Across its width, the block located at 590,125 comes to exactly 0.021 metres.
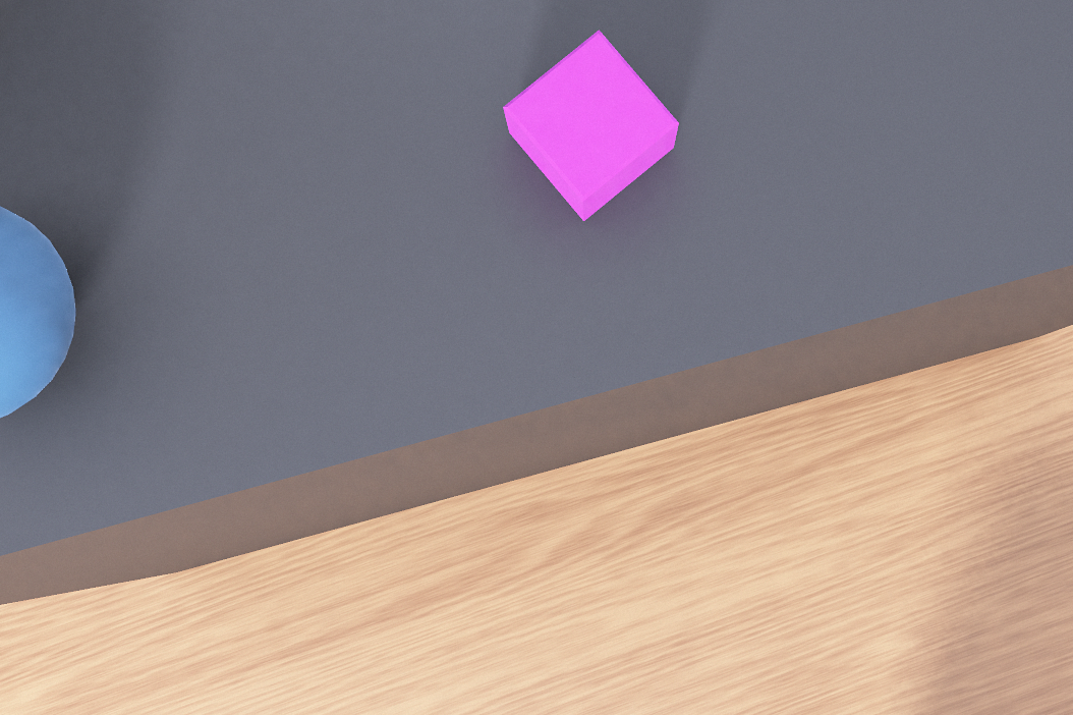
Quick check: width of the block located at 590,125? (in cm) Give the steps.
Real size ≈ 2.1 cm, as given
So the width is 2.1 cm.
